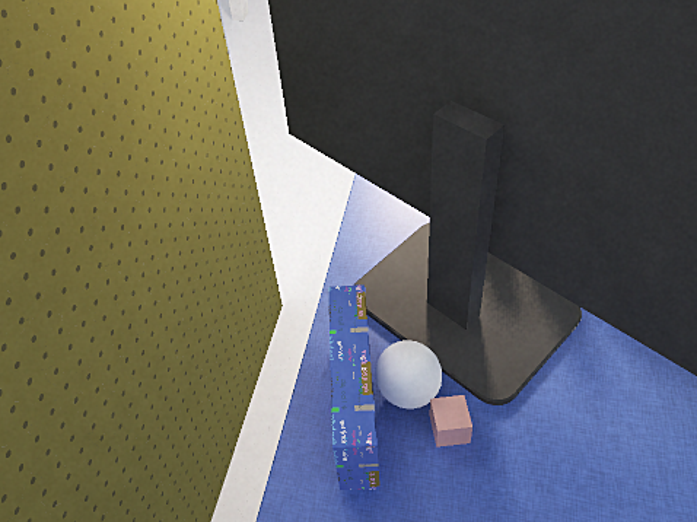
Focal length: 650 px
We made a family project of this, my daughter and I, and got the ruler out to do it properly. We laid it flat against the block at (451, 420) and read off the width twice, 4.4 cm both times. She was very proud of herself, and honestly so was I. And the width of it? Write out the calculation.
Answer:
Real span = 4.4 cm (from the question)
There's nothing to calculate: the width is 4.4 cm.
